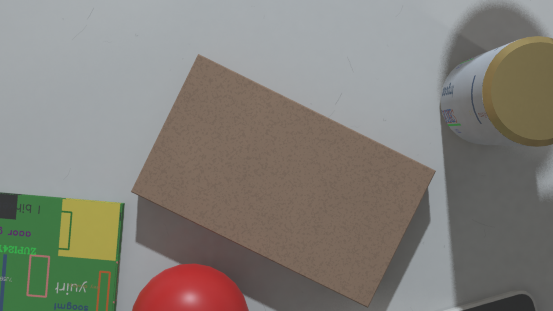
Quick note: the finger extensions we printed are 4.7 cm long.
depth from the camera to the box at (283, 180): 54.7 cm
